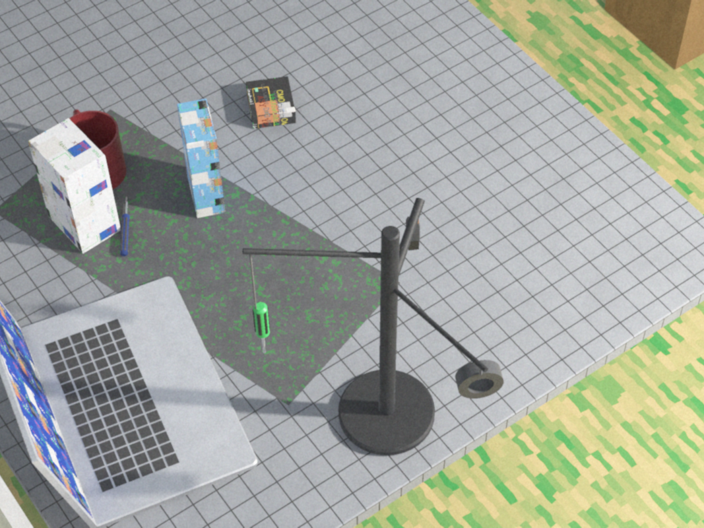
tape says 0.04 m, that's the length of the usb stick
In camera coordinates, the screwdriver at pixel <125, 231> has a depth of 2.28 m.
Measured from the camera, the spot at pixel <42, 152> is 2.16 m away.
